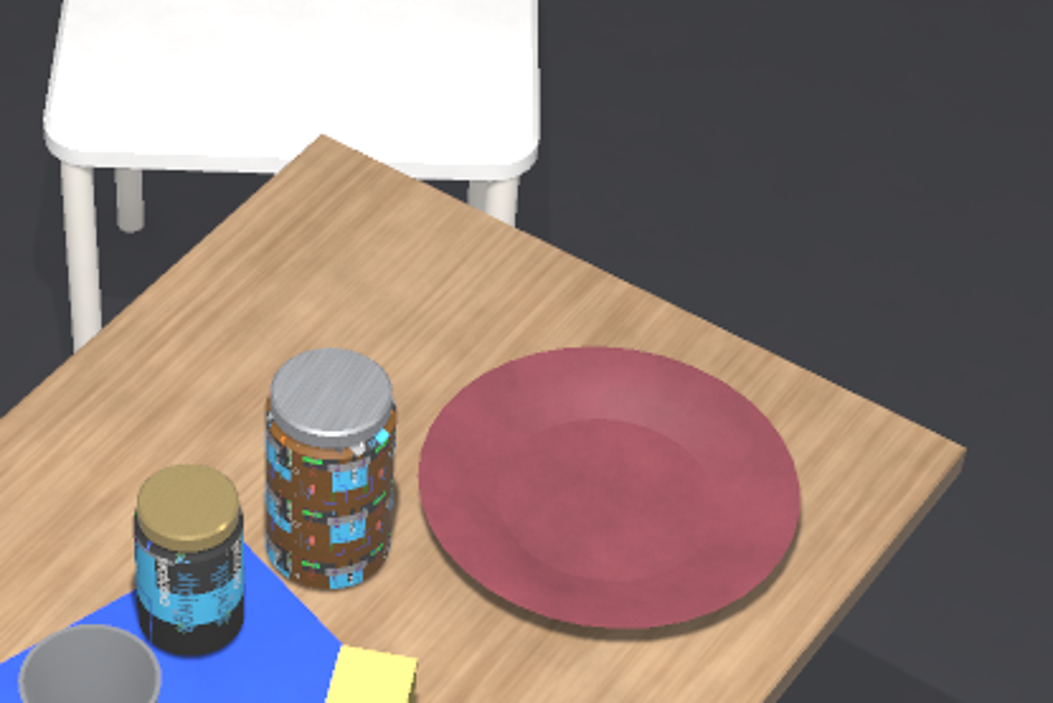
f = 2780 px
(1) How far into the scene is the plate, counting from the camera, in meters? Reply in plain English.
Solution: Roughly 1.88 meters from the viewpoint.
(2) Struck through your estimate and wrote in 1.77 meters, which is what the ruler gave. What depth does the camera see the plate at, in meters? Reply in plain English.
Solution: That's 1.77 meters.
